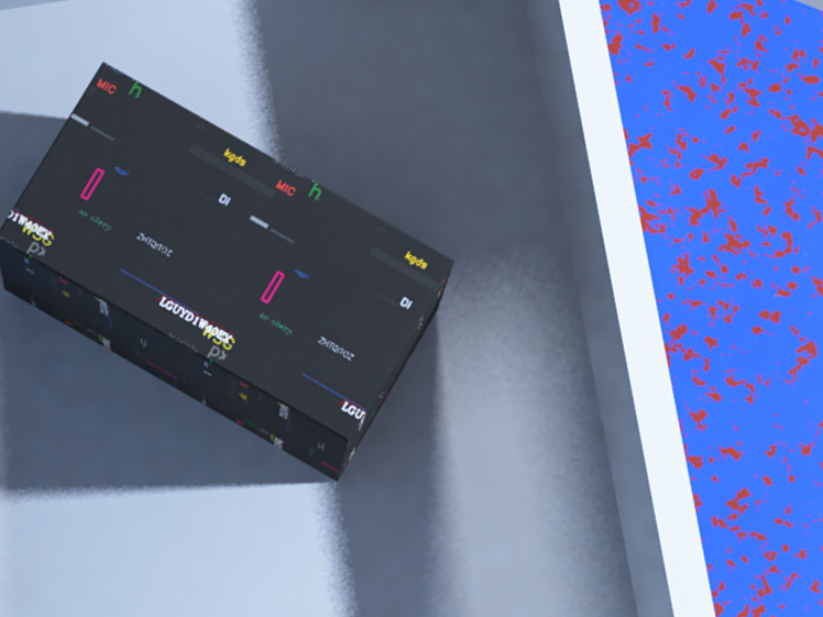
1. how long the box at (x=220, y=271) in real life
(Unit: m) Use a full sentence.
The longest visible dimension of the box at (x=220, y=271) is 0.125 m.
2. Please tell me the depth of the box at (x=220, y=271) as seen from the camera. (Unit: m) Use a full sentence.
The camera sees the box at (x=220, y=271) at a depth of 1.106 m.
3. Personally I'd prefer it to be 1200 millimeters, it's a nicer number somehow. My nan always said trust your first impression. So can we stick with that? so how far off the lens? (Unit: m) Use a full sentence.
The z-distance from the camera to the box at (x=220, y=271) is 1.106 m.
